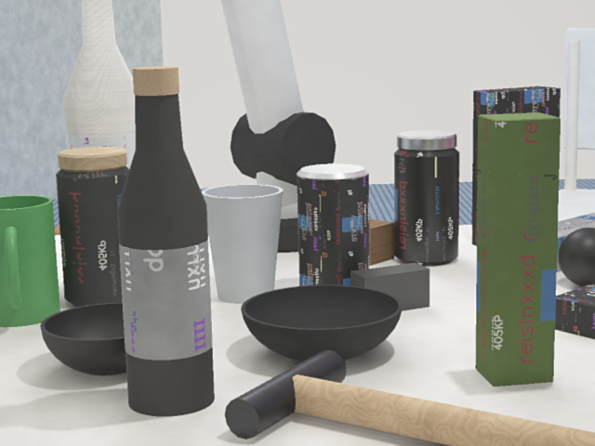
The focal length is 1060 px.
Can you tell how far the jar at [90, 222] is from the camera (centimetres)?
95.1 cm.
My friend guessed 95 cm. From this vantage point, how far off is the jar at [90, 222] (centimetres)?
95.1 cm.
